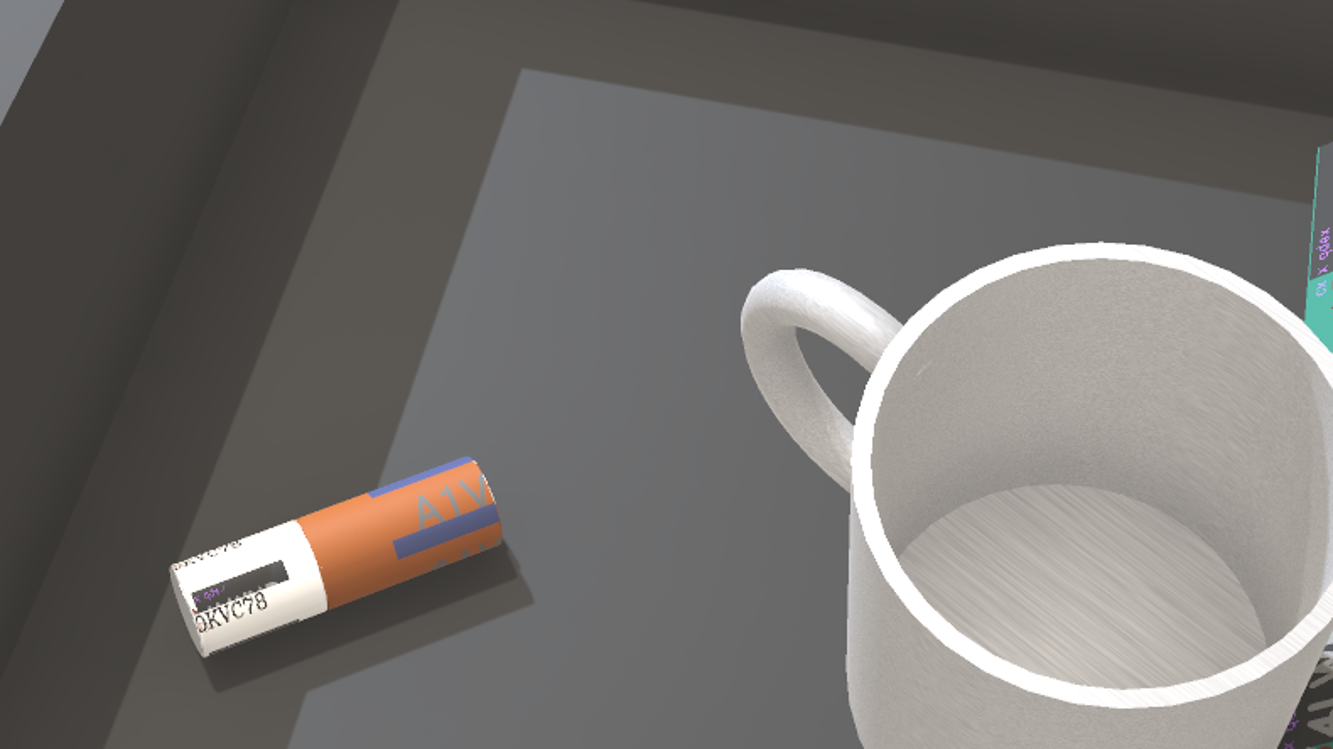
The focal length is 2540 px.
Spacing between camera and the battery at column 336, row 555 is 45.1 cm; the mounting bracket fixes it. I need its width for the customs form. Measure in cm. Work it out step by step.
Depth = 45.1 cm (your figure)
Endpoints: (320, 511), (354, 599)
Size in the image = sqrt((354 - 320)^2 + (599 - 511)^2) = 94 px
Actual size = depth * size in the image / focal length = 45.1 * 94 / 2540 = 1.7 cm
